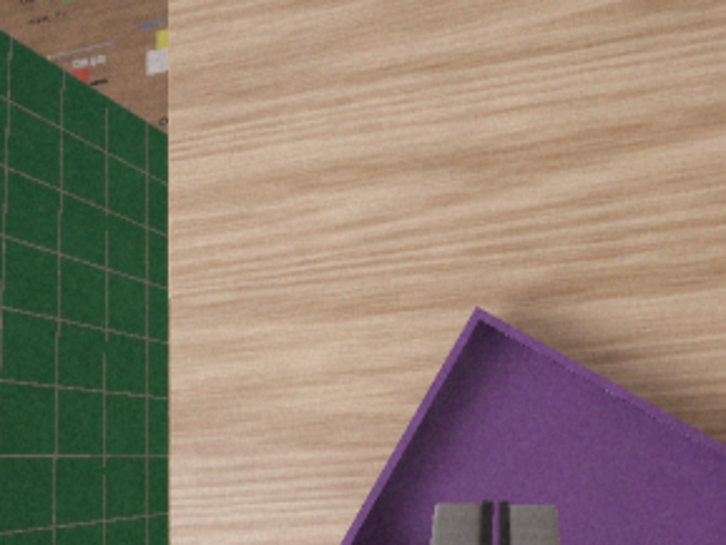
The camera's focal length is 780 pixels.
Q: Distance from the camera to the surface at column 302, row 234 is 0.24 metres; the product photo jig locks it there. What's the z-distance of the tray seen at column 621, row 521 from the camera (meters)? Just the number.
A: 0.183
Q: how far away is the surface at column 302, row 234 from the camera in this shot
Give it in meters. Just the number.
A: 0.24
